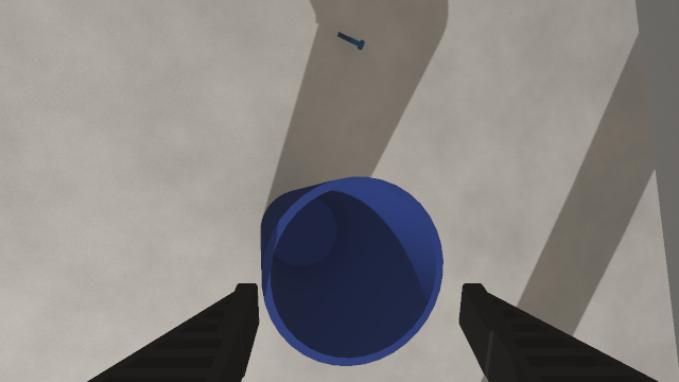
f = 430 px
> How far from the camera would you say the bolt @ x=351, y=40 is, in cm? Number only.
25
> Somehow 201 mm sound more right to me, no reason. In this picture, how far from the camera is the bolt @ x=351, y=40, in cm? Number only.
25
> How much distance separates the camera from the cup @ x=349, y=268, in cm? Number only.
22.2
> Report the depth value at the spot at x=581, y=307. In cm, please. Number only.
31.5
